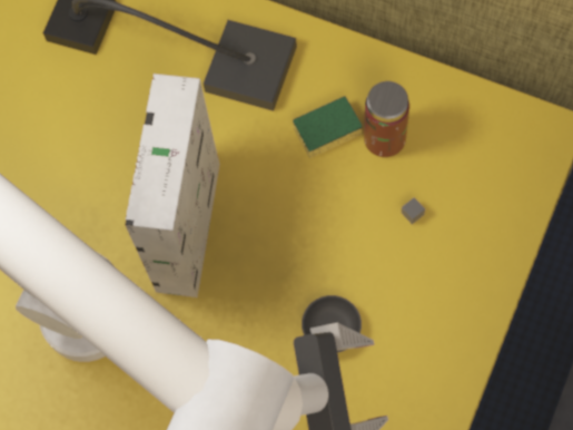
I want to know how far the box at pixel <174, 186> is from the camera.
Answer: The depth is 1528 millimeters.
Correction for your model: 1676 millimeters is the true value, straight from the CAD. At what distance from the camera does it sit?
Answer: 1676 millimeters.
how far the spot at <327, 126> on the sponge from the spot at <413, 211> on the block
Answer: It comes to 194 millimeters.
